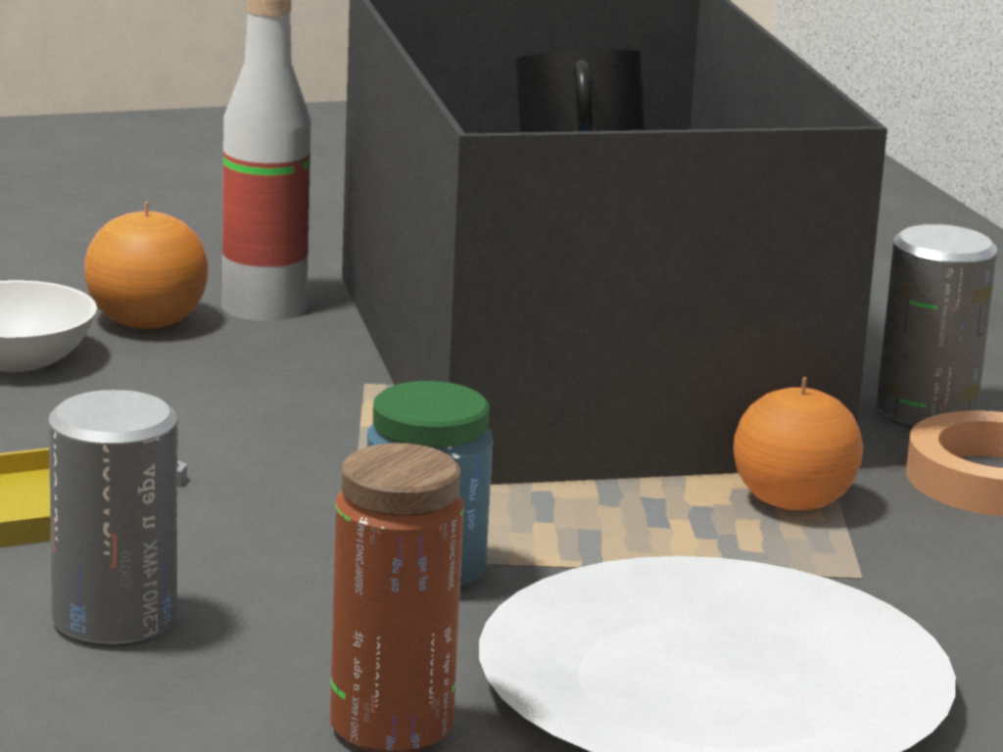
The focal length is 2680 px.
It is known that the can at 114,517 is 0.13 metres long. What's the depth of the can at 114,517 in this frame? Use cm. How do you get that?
True size ≈ 13.0 cm (given)
Edges: (113, 390), (113, 646)
Apparent size = 646 − 390 = 256 px
Depth = focal length × true size ÷ apparent size = 2680 × 13.0 ÷ 256 = 136.1 cm
